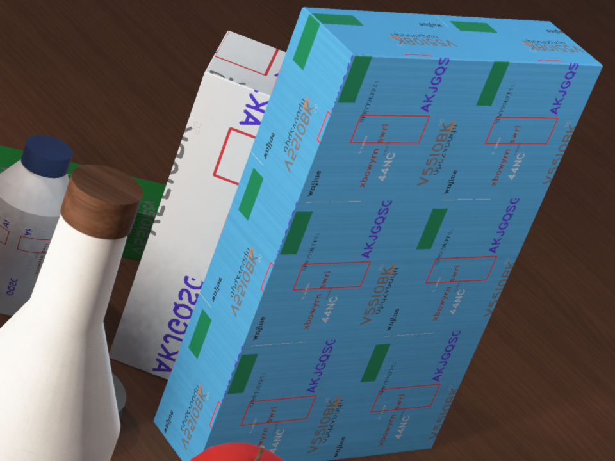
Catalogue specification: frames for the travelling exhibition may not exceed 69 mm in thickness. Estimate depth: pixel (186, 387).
Pixel (186, 387) sits about 1142 mm away.
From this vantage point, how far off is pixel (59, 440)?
That's 797 mm.
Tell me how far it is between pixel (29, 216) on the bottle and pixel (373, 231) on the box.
Roughly 229 mm.
